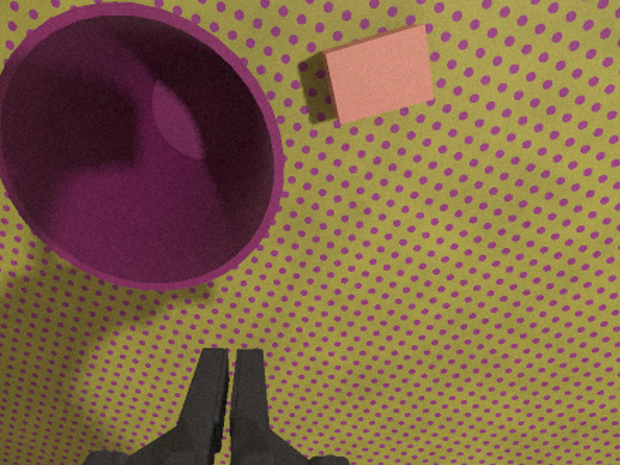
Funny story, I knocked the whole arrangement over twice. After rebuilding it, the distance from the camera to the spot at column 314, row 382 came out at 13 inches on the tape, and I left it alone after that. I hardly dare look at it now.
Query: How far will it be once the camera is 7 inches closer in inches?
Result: That comes to 6 inches.
